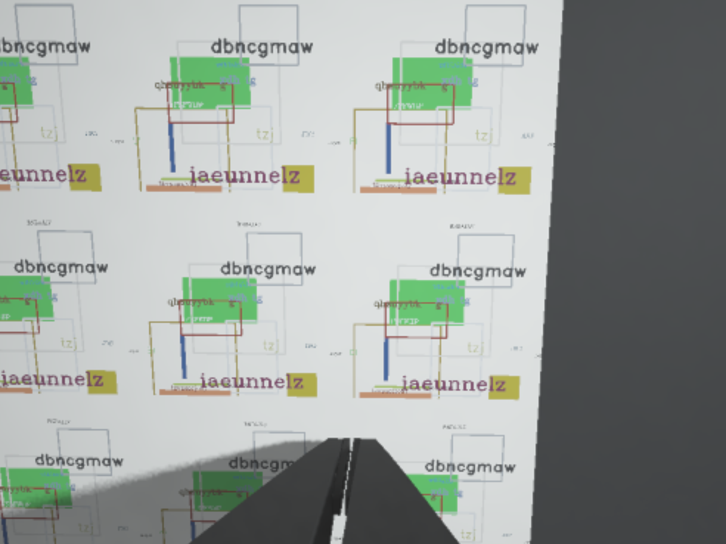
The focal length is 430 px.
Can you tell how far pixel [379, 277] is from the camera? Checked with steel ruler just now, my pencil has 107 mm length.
approximately 136 mm
